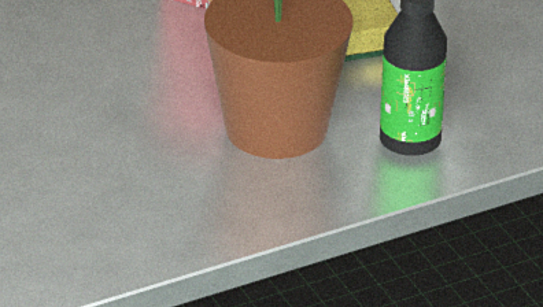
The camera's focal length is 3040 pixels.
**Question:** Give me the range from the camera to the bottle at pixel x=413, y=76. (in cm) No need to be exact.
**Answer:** 263 centimeters

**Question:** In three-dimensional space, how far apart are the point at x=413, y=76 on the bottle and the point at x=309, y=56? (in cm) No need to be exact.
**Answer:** 10 centimeters

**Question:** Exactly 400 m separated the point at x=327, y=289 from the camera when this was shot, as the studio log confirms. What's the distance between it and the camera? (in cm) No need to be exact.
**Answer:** That 400 m doesn't fit this picture. I'd estimate 402 centimeters.

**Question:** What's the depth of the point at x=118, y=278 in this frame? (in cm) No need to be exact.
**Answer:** 254 centimeters

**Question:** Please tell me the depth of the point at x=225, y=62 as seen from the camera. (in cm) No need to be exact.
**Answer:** 262 centimeters

